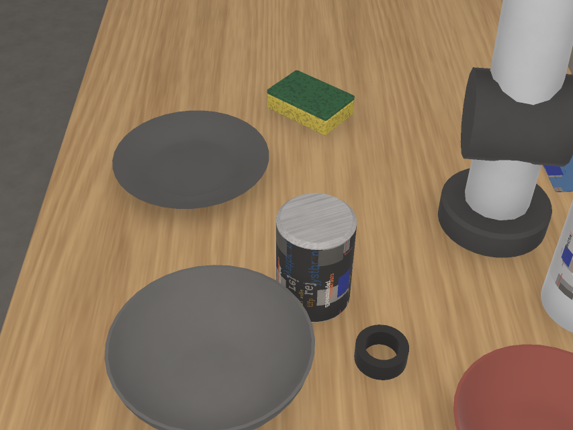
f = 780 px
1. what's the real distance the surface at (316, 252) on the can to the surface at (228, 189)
22.9 cm
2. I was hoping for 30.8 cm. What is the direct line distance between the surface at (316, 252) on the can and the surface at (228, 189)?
22.9 cm
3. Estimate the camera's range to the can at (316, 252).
68.8 cm
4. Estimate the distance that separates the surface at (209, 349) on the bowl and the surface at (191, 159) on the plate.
28.5 cm
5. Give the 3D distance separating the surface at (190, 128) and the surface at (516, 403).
50.8 cm
